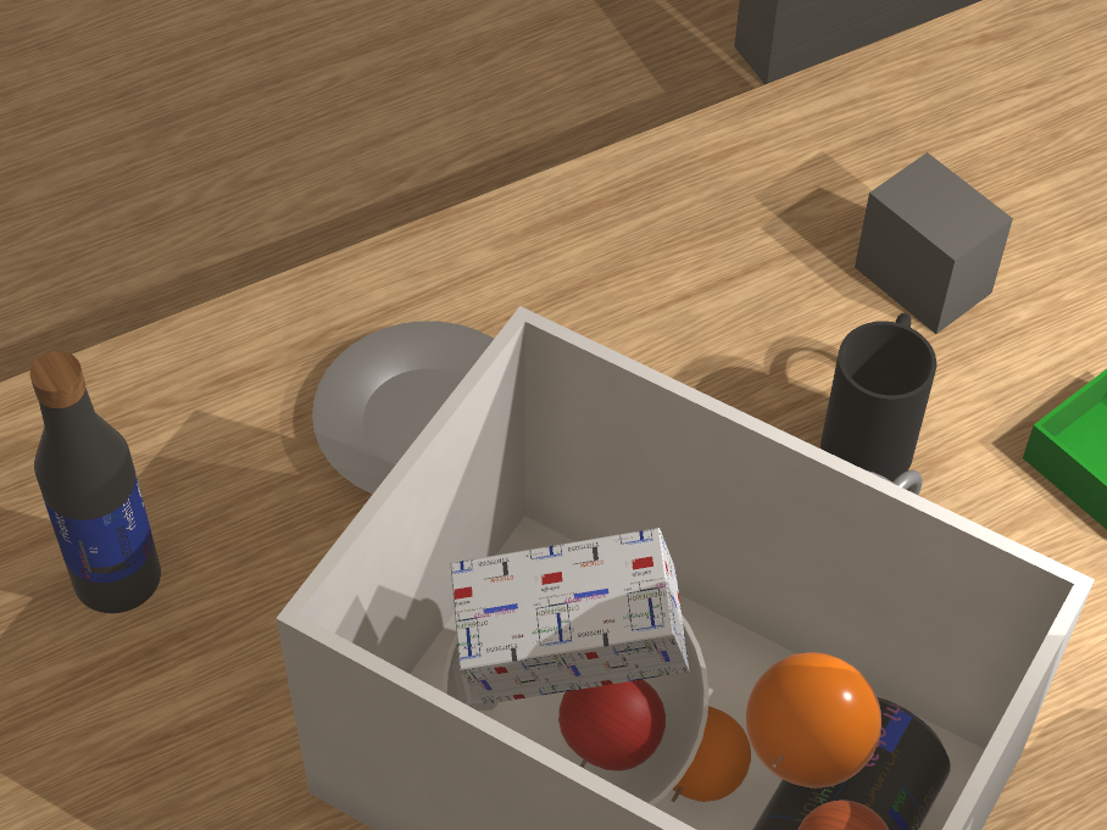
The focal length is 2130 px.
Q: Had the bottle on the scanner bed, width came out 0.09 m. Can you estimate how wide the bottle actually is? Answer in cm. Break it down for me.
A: Actual span ≈ 9.0 cm (given)
There's nothing to calculate: the width is 9.0 cm.
